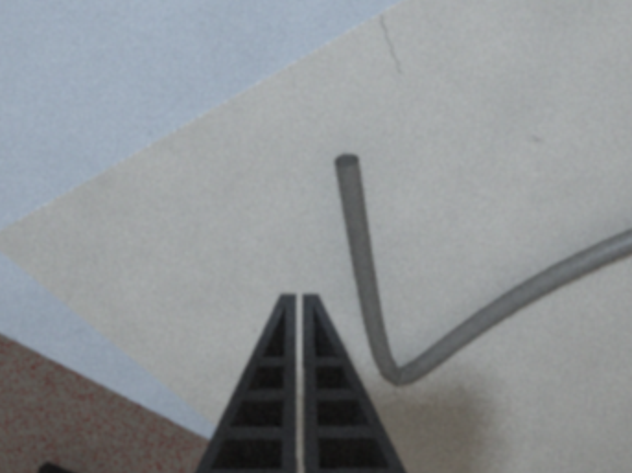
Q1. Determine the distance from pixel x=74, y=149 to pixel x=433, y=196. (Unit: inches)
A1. approx. 3.3 inches

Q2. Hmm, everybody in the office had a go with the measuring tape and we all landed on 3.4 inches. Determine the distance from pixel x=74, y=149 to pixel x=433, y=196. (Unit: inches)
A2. 3.4 inches

